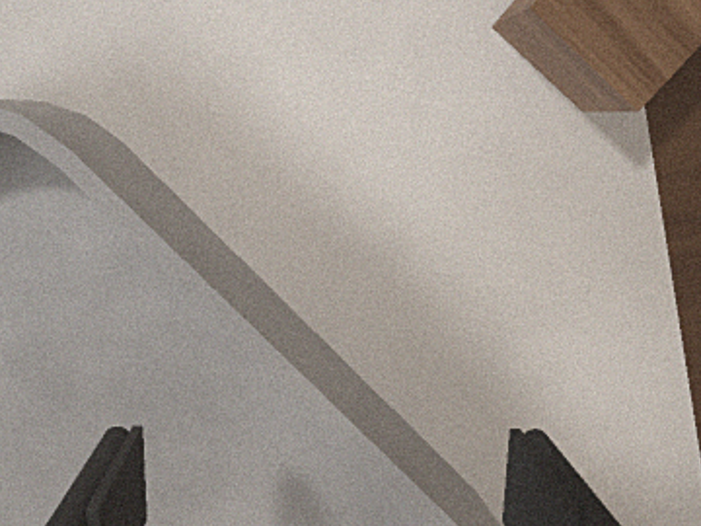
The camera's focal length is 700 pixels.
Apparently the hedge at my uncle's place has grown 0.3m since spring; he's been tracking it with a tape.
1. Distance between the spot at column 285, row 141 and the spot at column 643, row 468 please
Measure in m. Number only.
0.173
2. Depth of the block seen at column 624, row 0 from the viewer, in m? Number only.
0.186
